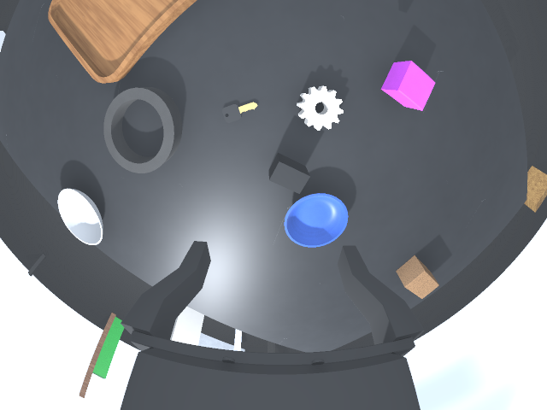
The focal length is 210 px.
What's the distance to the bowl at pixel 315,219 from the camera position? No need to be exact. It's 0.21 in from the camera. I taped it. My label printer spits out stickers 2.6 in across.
Roughly 11 in. The 0.21 in figure must have the wrong number or unit.
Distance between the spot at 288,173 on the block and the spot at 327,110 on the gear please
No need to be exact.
3 in
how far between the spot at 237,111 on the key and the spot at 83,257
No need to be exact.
98 in
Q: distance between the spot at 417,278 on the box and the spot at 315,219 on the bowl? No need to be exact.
9 in
